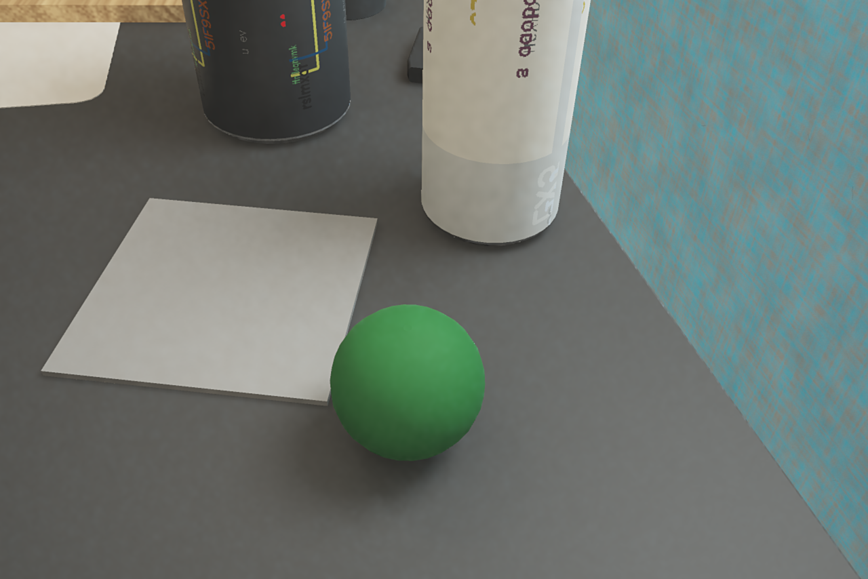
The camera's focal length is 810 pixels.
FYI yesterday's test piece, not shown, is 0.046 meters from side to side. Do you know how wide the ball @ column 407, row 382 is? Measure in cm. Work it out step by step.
Depth ~ 21.4 cm
Edge pixels: (338, 348), (476, 417)
Apparent size = sqrt((476 - 338)**2 + (417 - 348)**2) = 154 px
Actual size = depth * apparent size / focal length = 21.4 * 154 / 810 = 4.1 cm
